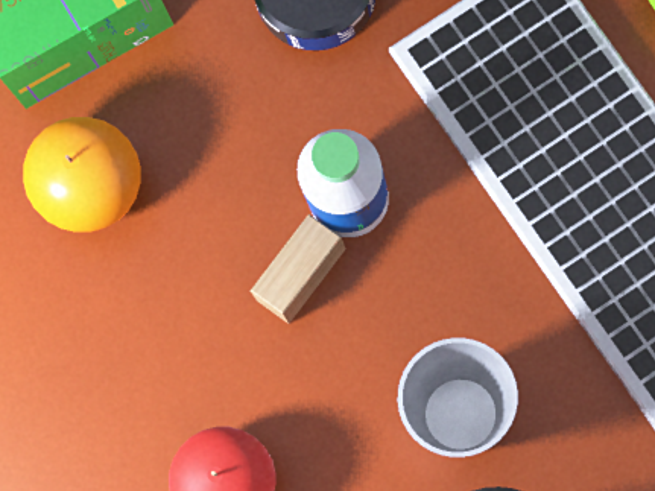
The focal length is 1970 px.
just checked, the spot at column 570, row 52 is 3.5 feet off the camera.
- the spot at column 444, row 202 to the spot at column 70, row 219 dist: 0.6 feet
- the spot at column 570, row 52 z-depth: 3.5 feet
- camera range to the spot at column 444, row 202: 3.5 feet
